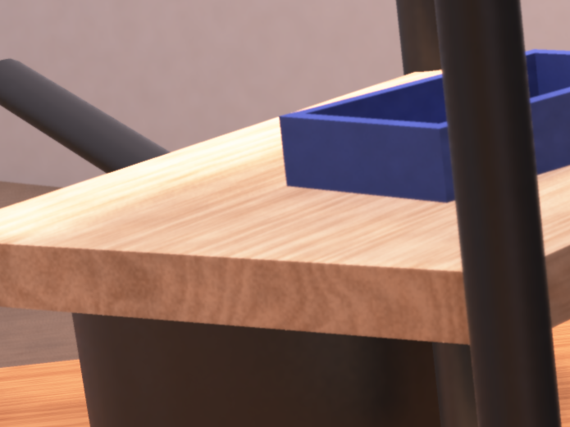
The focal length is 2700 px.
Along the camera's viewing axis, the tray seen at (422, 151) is 27.7 inches out.
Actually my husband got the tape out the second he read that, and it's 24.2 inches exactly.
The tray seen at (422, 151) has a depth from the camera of 24.2 inches.
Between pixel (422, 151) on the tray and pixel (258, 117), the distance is 129.7 inches.
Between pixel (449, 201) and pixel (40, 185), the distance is 146.9 inches.
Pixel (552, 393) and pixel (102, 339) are 14 inches apart.
